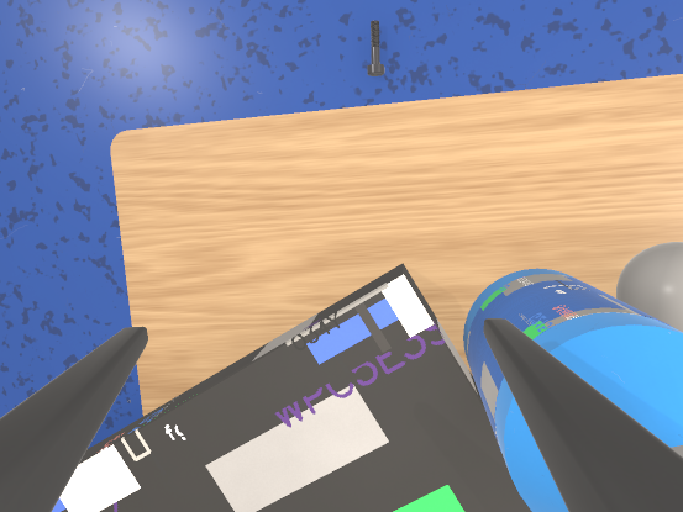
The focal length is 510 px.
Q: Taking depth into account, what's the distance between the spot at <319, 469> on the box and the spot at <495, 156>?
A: Estimated: 6.2 inches.
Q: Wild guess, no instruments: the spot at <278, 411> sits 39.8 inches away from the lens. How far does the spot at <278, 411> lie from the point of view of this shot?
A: The spot at <278, 411> sits about 8.7 inches away.
